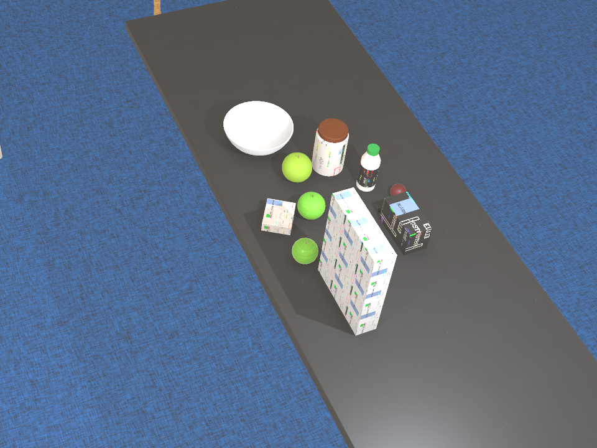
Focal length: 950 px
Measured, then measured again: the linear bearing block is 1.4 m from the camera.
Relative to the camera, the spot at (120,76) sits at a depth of 3.9 m.
